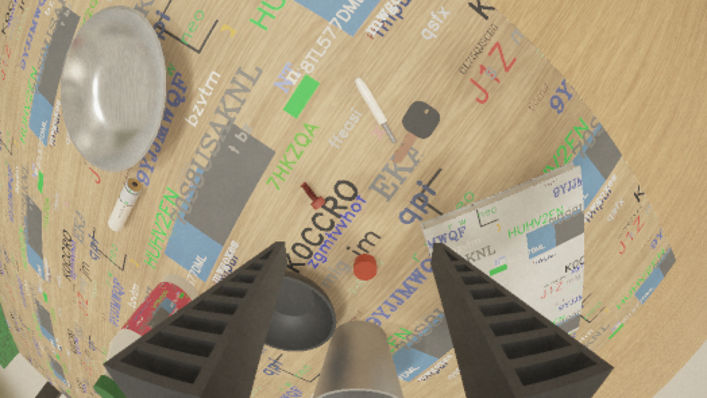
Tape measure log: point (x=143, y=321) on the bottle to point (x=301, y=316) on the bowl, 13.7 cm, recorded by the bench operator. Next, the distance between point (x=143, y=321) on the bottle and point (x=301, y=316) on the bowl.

I get 13.7 cm.

